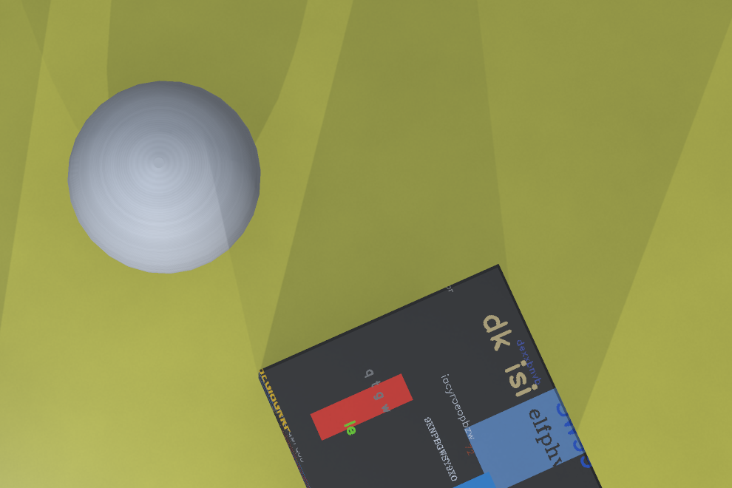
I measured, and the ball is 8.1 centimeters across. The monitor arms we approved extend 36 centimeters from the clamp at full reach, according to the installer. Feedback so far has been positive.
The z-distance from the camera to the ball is 63.6 centimeters.
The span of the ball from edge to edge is 8.1 centimeters.
